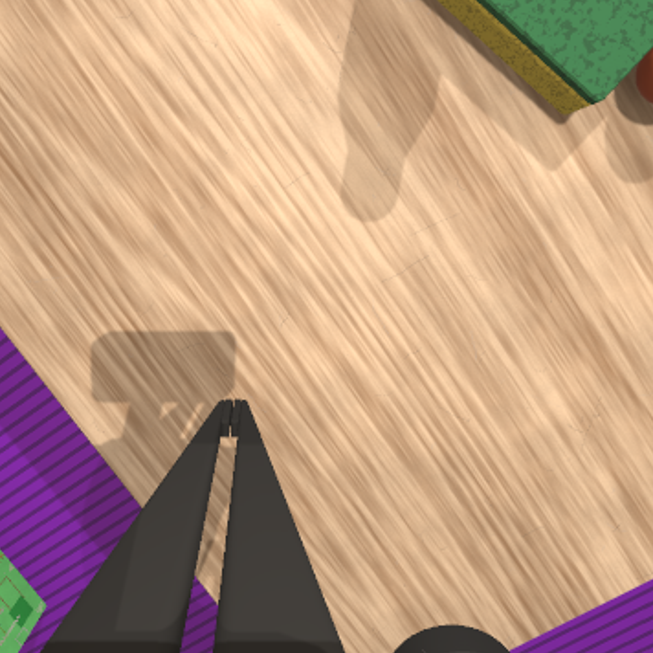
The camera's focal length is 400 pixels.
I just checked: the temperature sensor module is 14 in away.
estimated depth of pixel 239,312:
9 in
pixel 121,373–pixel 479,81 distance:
11 in
